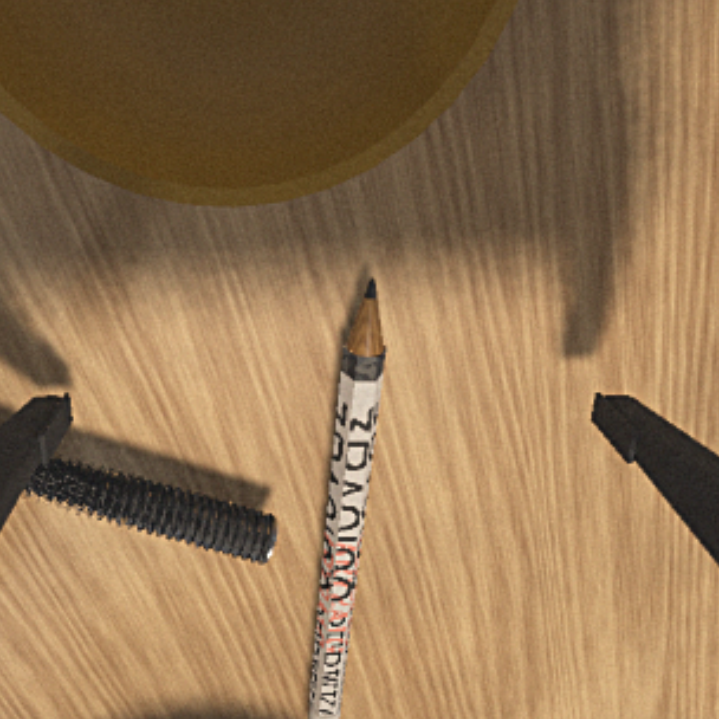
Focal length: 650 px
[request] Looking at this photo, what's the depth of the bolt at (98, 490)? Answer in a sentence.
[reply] It's roughly 14 centimetres from the lens.
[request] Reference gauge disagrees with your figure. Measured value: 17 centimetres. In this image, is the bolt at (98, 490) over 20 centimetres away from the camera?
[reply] No
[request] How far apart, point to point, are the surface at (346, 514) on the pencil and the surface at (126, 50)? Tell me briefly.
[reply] 14 centimetres
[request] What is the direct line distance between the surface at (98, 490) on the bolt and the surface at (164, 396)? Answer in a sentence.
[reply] I get 3 centimetres.
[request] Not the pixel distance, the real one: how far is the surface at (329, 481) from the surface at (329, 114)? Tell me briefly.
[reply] Straight line: 11 centimetres.
